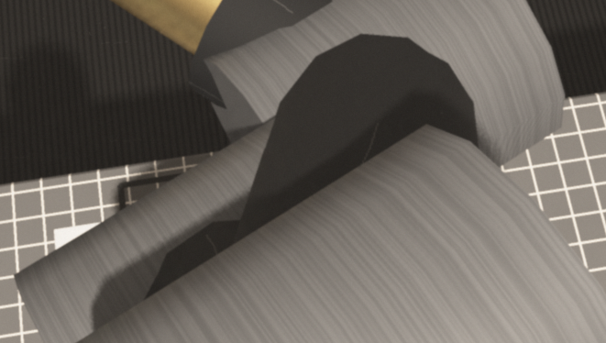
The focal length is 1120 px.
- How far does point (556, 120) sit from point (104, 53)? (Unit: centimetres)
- 131.6 centimeters.
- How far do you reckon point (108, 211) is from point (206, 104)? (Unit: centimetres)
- 106.6 centimeters.
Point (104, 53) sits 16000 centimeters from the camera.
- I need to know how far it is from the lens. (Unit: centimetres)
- I think there's been a mix-up: it looks like 170.4 centimeters, not 16000 centimeters.
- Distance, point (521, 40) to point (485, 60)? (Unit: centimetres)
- 1.7 centimeters.
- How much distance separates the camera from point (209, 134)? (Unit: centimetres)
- 165.2 centimeters.
